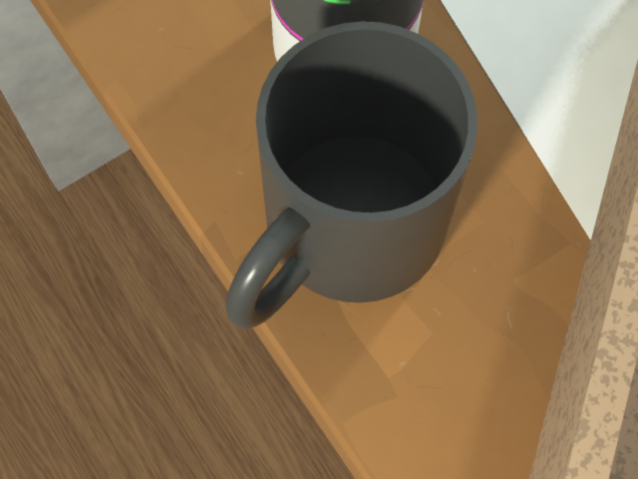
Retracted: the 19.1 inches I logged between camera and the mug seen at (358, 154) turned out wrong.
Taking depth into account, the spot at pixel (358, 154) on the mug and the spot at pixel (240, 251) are 2.4 inches apart.
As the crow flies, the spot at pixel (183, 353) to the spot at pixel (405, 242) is 39.4 inches.
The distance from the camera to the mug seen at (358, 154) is 17.6 inches.
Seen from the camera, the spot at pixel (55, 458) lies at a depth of 51.3 inches.
